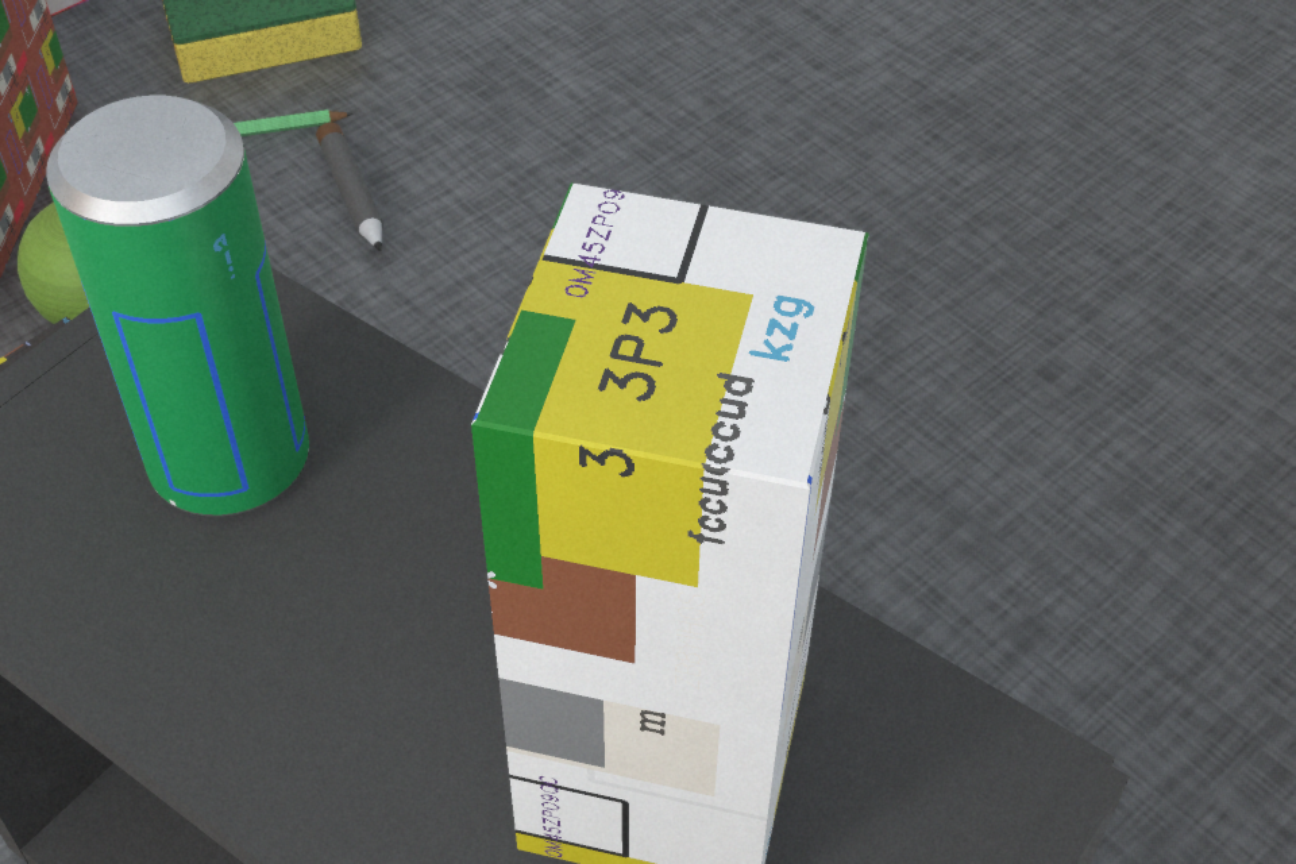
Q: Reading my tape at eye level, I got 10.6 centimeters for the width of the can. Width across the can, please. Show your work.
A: True span ≈ 10.6 cm (your figure)
There's nothing to calculate: the width is 10.6 cm.
